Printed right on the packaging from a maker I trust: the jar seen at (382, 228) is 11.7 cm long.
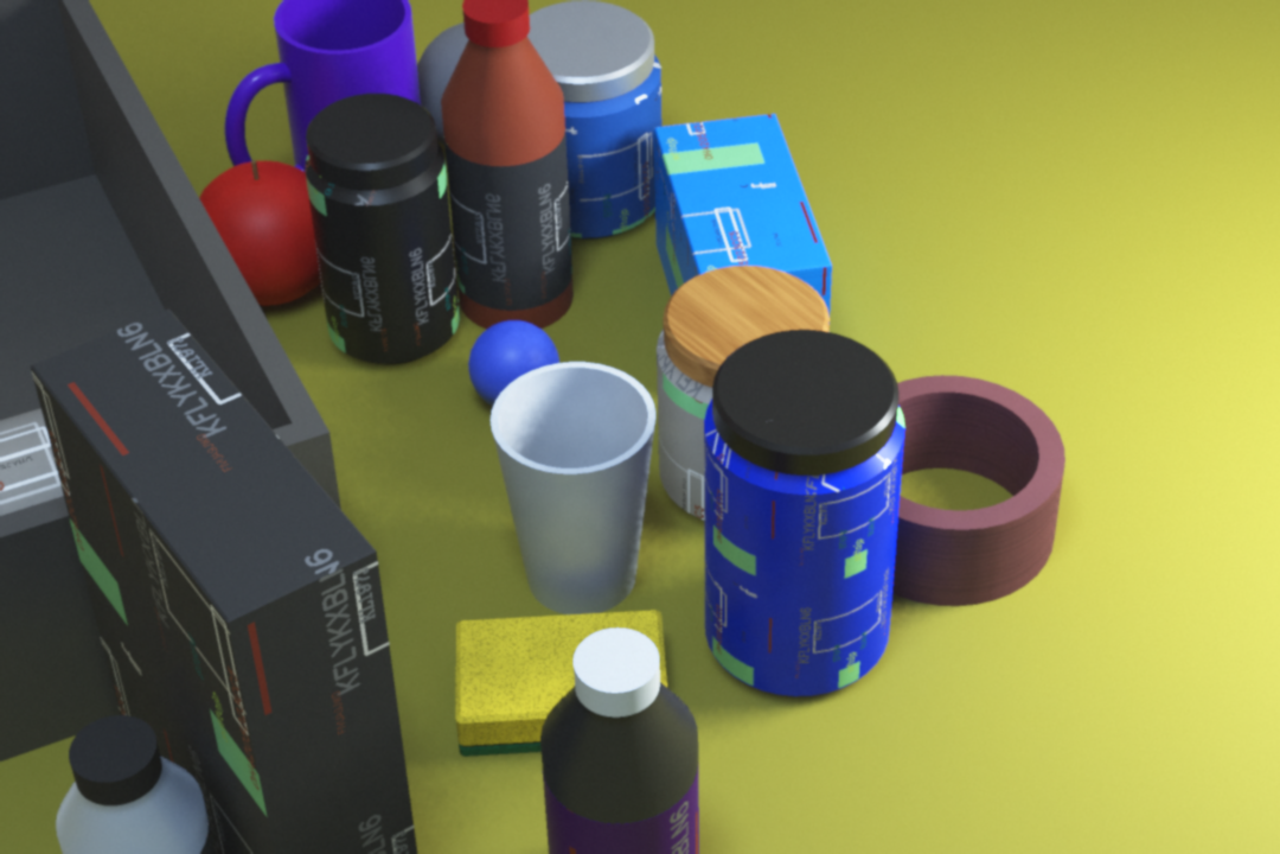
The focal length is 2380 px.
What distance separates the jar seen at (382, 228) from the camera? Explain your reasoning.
Physical span ≈ 11.7 cm (your figure)
Opposite edges: (365, 94), (399, 363)
Apparent span = √((399 − 365)² + (363 − 94)²) = 271 px
Depth = focal length × physical span ÷ apparent span = 2380 × 11.7 ÷ 271 = 102.8 cm
